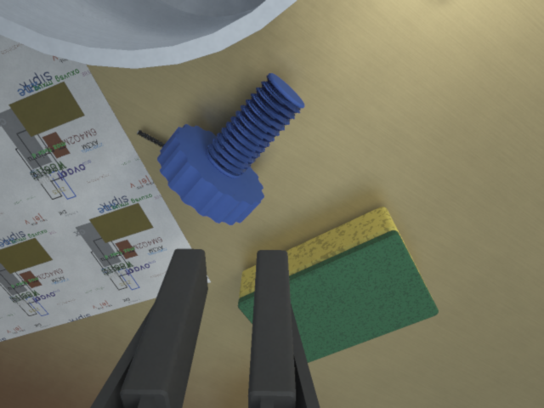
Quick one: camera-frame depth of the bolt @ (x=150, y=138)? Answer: 18.3 centimeters
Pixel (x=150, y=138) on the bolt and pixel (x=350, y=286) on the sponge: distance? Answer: 12.2 centimeters
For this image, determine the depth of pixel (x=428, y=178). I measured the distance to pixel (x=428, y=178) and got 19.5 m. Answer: Roughly 19.5 centimeters. The 19.5 m figure must have the wrong number or unit.
